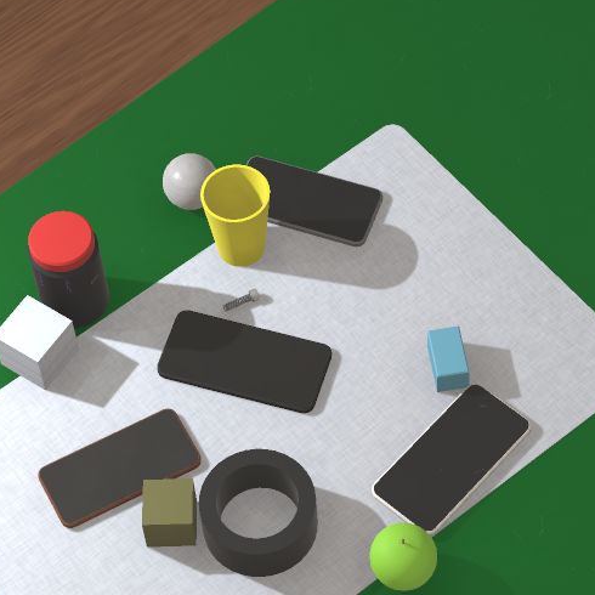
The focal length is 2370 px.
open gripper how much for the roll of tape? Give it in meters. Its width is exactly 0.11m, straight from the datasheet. According to the information above, 0.11m.
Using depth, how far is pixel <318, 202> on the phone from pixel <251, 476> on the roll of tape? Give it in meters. 0.33m
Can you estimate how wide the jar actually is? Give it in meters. 0.07m
